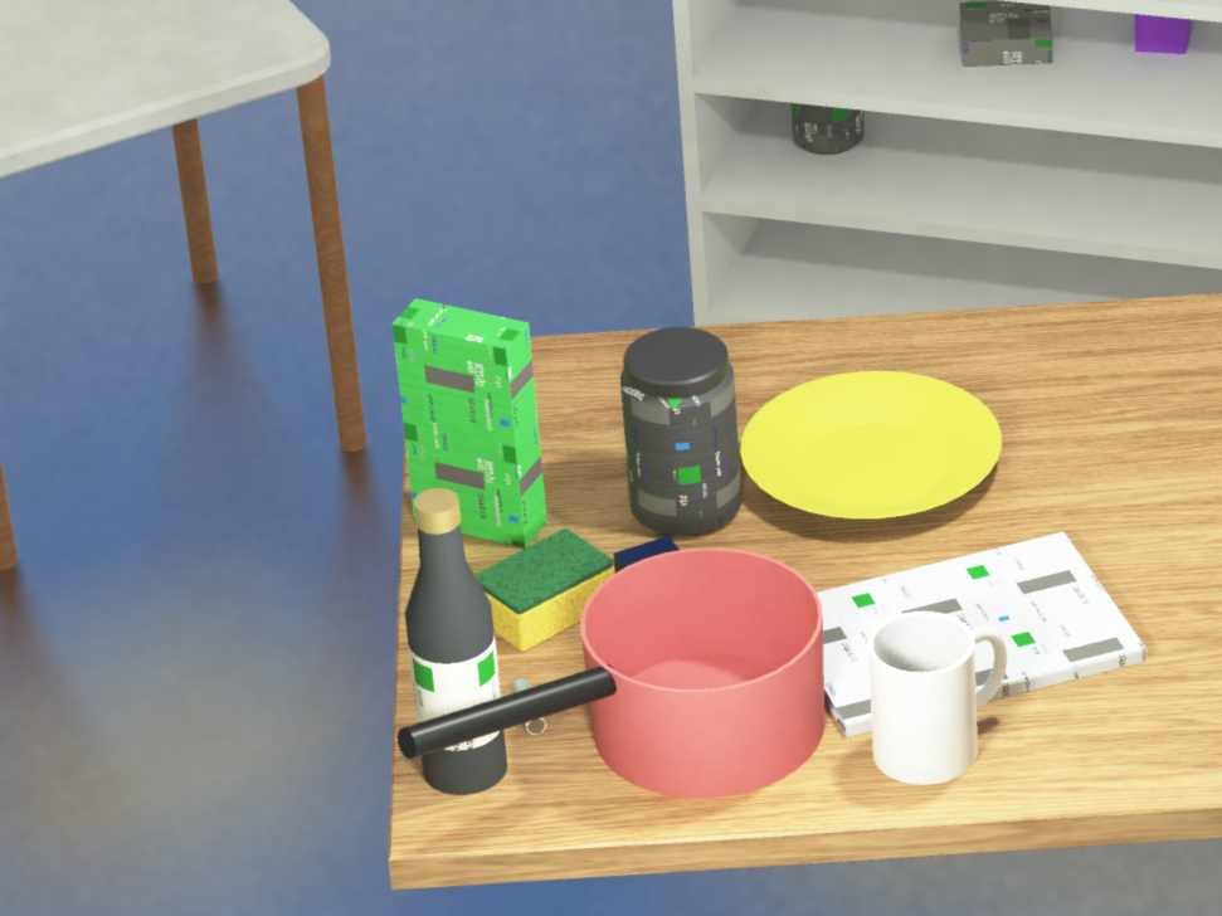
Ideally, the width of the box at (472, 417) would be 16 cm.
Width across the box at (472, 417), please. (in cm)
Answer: 10cm wide.
